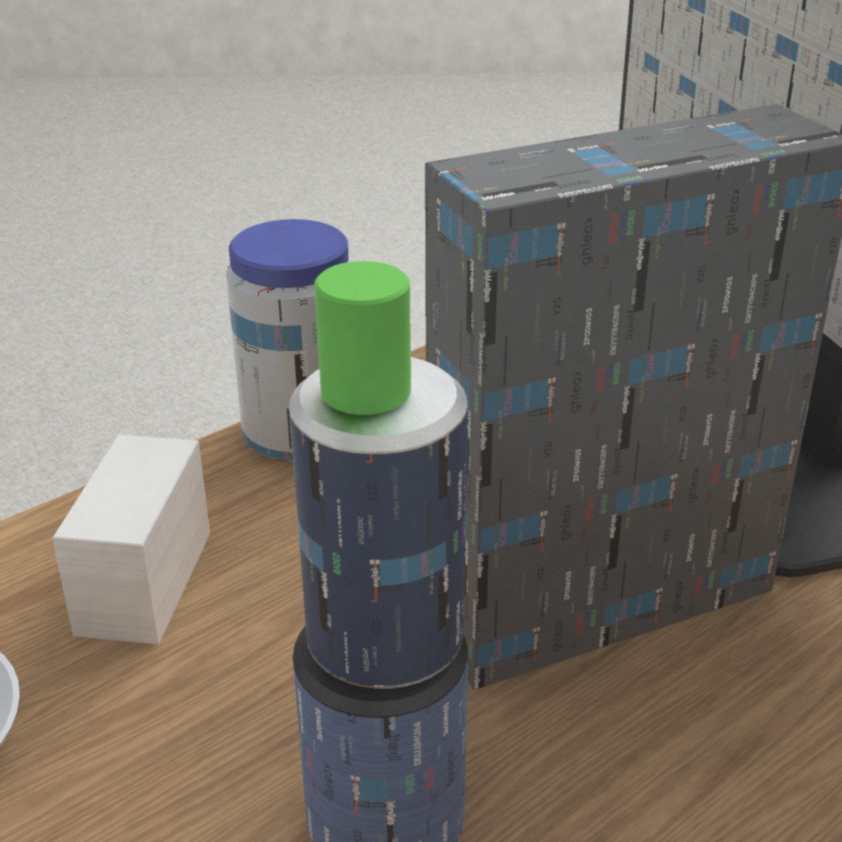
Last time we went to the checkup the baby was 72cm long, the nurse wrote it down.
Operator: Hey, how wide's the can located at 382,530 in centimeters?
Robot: 6.4cm.
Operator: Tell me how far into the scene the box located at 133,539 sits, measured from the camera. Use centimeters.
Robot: 63.5cm.
